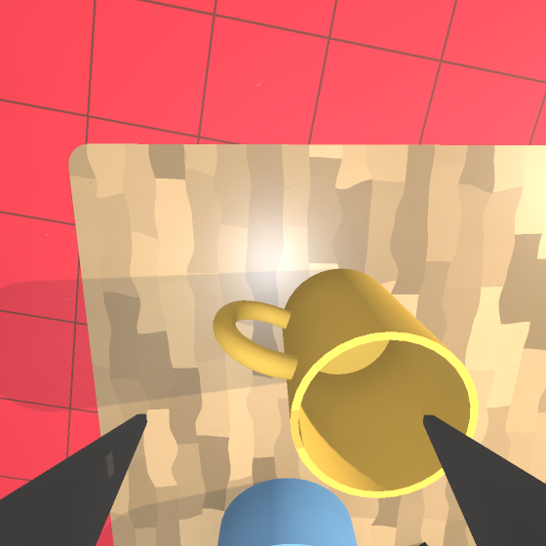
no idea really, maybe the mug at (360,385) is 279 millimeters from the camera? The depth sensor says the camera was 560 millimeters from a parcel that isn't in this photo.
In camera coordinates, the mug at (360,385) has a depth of 221 millimeters.
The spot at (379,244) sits 222 millimeters from the camera.
